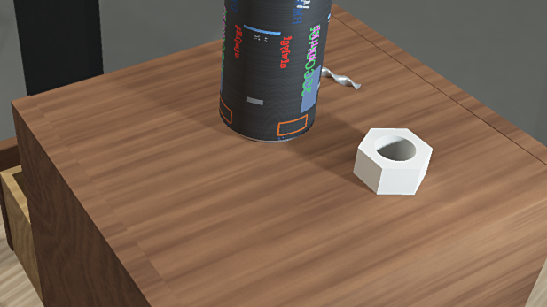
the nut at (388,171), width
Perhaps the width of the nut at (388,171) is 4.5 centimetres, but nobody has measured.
3.4 centimetres

